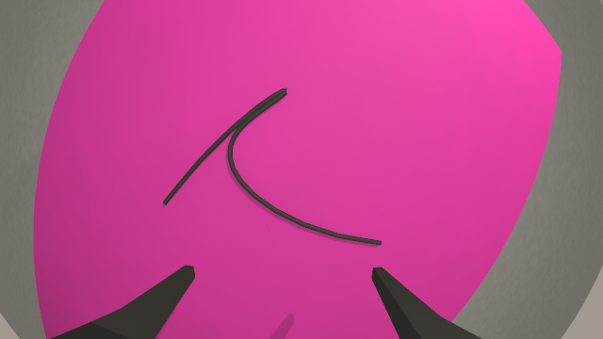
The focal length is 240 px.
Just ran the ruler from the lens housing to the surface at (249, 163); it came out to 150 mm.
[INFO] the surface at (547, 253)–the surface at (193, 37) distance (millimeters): 2001
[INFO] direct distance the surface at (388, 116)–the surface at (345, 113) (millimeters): 30
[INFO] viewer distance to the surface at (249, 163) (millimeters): 150
